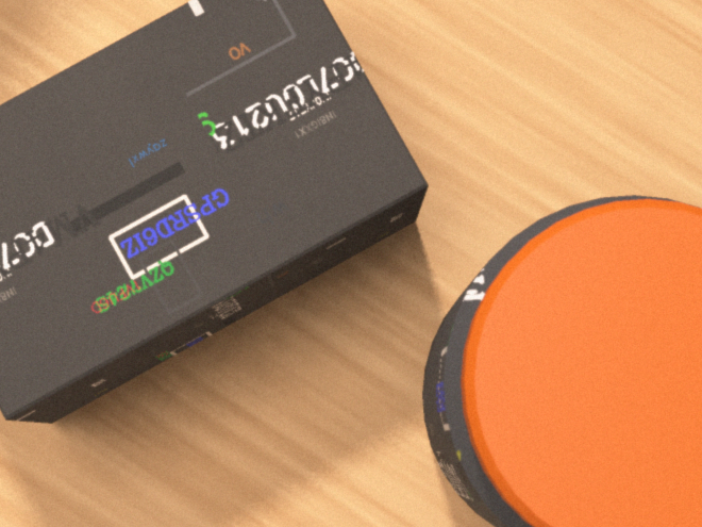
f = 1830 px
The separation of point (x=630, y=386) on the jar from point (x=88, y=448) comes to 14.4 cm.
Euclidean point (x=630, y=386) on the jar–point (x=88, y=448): 14.4 cm
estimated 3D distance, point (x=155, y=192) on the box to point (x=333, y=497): 8.9 cm
